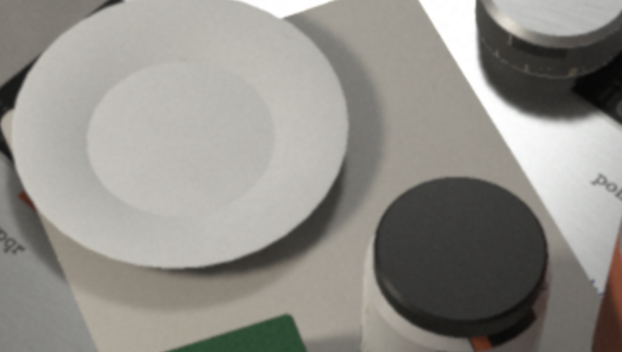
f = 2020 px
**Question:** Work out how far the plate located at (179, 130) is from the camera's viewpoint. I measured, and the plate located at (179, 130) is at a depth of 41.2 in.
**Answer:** 41.2 in

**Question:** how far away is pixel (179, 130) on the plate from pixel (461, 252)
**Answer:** 8.2 in

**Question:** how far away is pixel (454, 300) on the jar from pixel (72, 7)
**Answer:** 55.4 in

